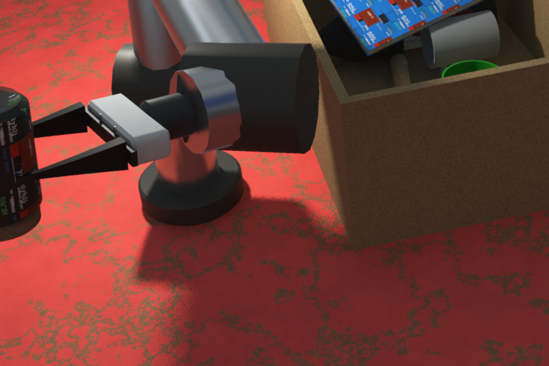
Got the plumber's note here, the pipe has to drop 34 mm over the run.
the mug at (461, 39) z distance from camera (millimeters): 1520
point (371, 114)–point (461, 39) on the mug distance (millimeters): 410
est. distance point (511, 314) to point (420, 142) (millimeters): 226
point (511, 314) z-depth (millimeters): 1165
